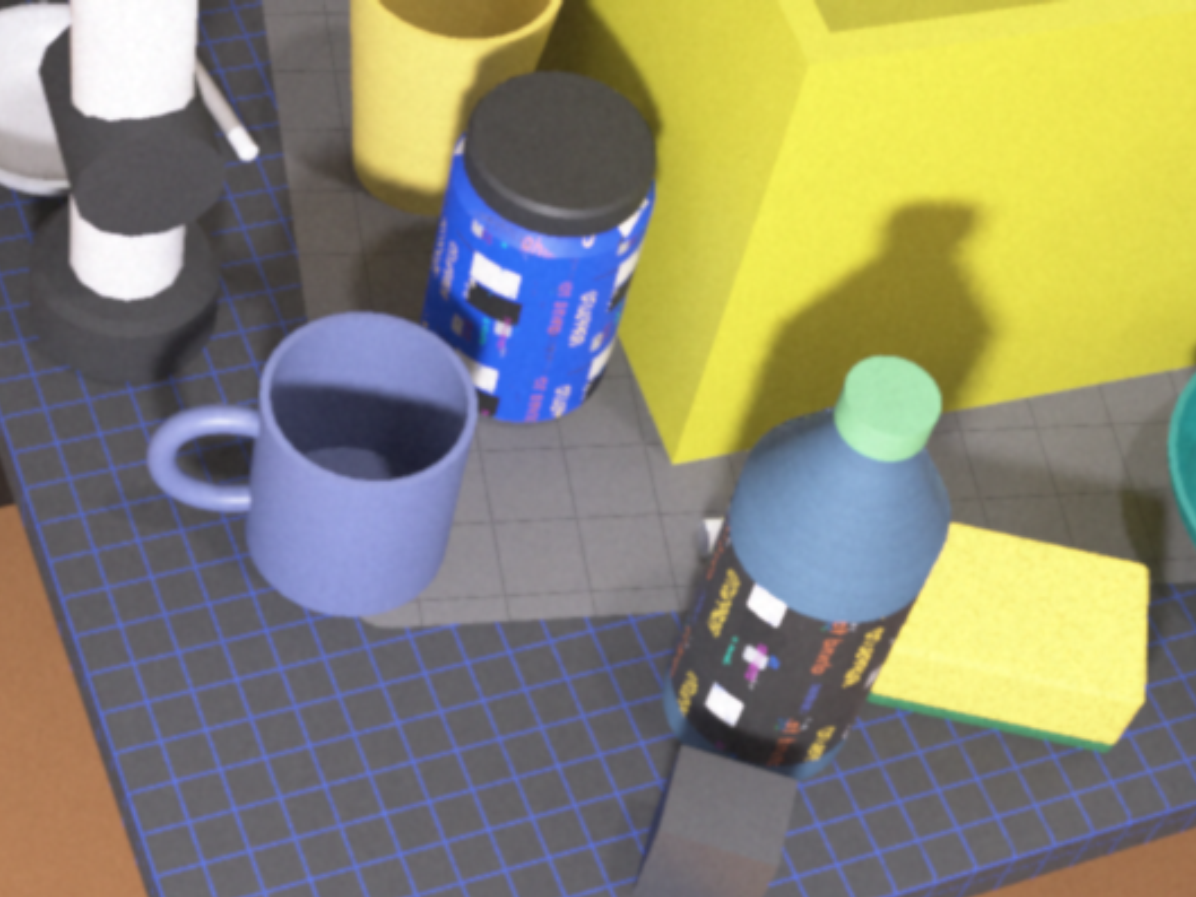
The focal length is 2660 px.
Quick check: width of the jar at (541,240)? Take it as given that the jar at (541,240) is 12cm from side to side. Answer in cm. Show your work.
True size = 12.0 cm, as given
There's nothing to calculate: the width is 12.0 cm.
